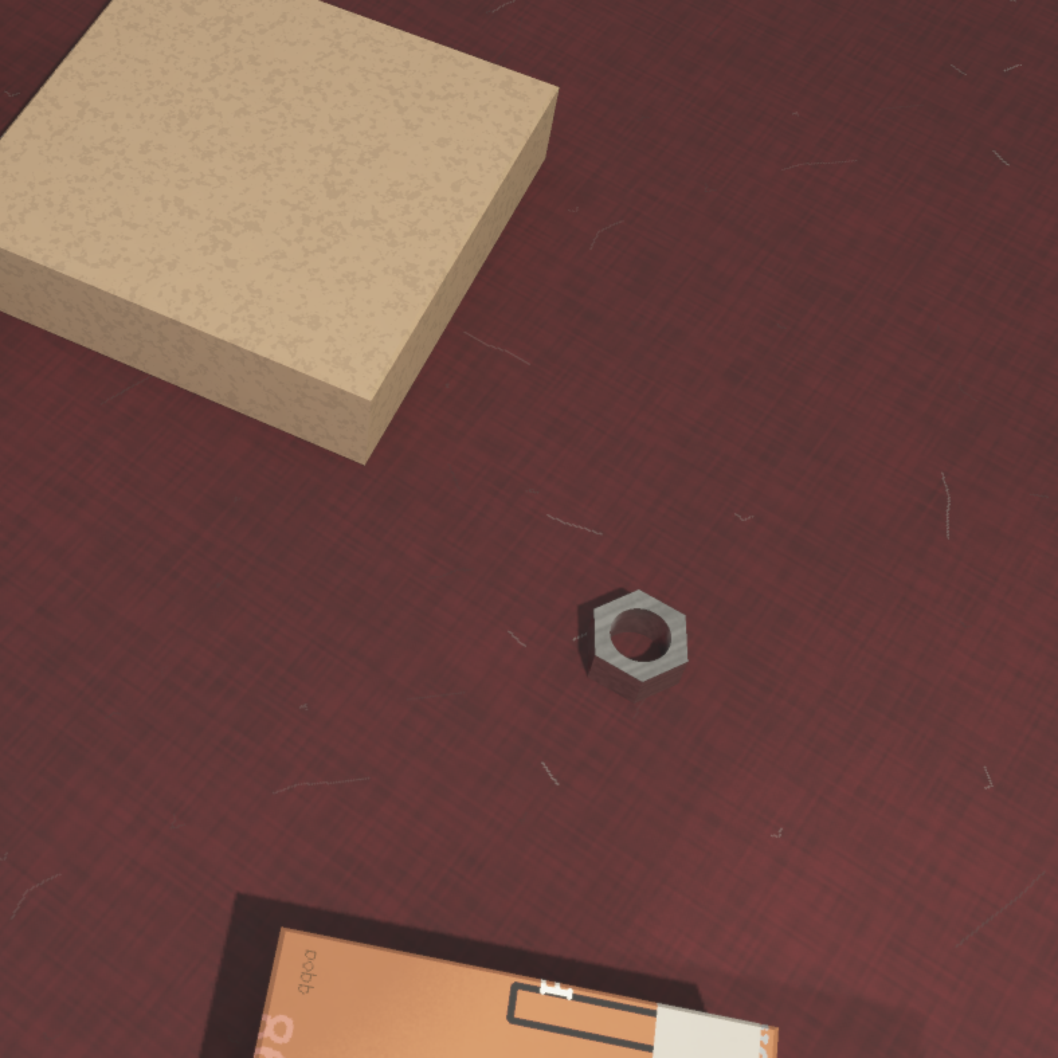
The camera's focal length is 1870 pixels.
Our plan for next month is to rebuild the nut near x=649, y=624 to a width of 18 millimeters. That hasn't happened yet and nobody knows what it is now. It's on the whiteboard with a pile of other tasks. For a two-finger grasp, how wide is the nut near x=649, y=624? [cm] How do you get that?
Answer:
Depth ≈ 32.6 cm
Endpoints: (590, 621), (682, 671)
Apparent size = √((682 - 590)² + (671 - 621)²) = 105 px
True size = depth · apparent size / focal length = 32.6 · 105 / 1870 = 1.8 cm
